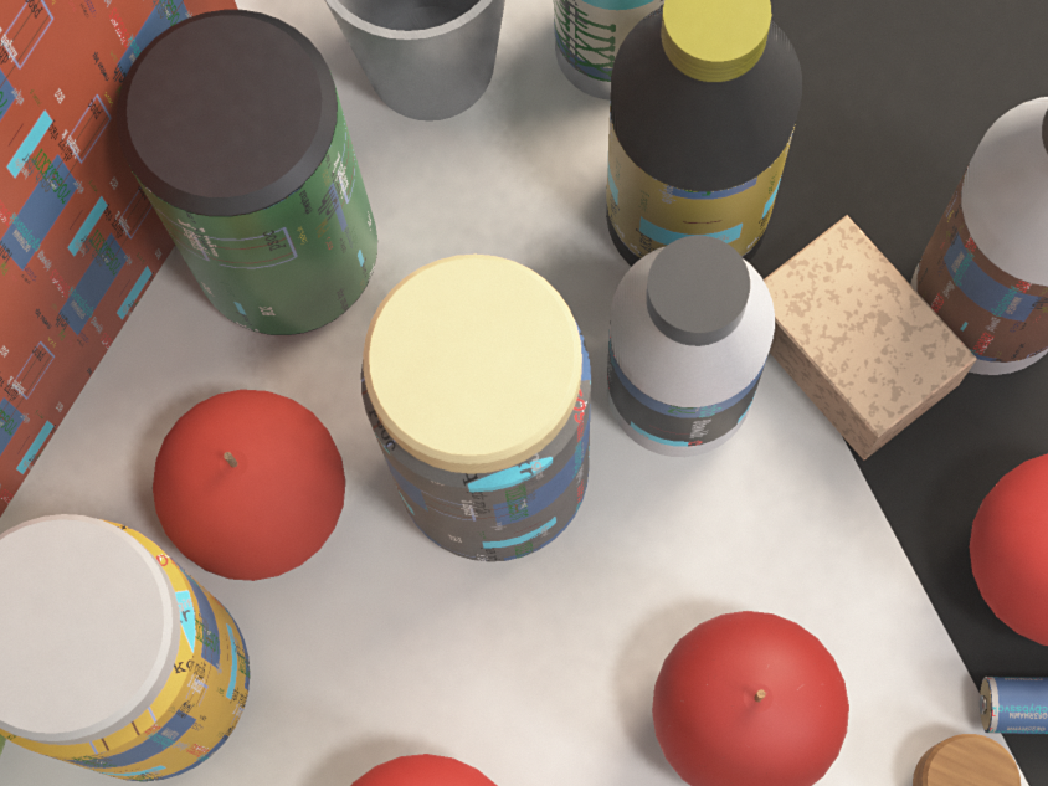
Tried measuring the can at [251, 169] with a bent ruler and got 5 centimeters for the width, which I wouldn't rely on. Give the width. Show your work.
Distance ~ 55.7 cm
Endpoints: (152, 203), (352, 143)
Size in pixels = sqrt((352 - 152)**2 + (203 - 143)**2) = 209 px
Focal length ~ 1870 px
Actual size = distance * size in pixels / focal length = 55.7 * 209 / 1870 = 6.2 cm
